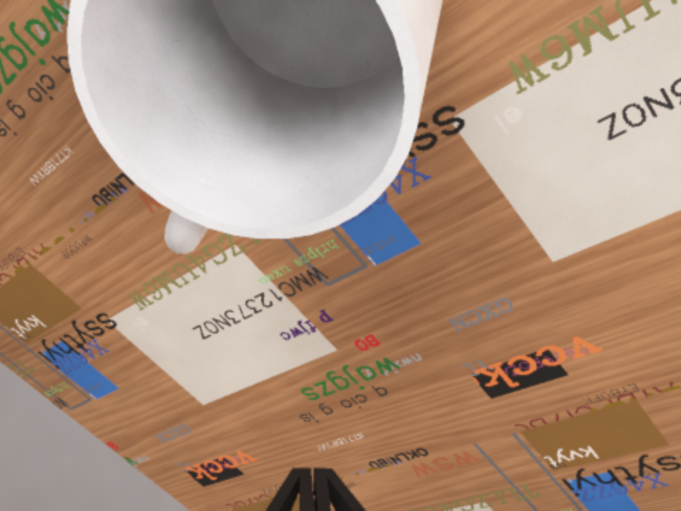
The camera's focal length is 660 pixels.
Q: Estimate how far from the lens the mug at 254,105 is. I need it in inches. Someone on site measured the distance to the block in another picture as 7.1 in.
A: 7.8
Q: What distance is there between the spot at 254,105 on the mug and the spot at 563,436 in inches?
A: 8.2
